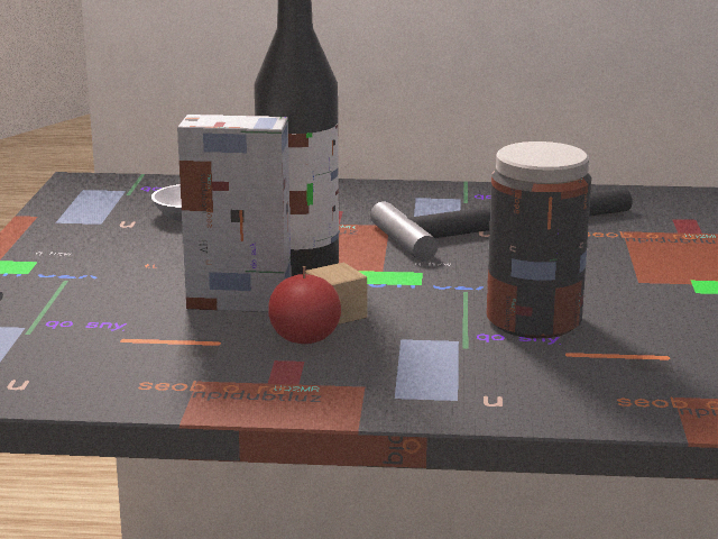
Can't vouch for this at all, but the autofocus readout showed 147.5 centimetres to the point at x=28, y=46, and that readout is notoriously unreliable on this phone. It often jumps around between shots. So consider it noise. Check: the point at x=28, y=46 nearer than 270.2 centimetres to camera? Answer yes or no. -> No.
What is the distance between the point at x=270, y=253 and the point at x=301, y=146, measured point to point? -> 10.1 centimetres.
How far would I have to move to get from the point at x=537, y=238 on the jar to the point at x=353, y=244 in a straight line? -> 29.5 centimetres.
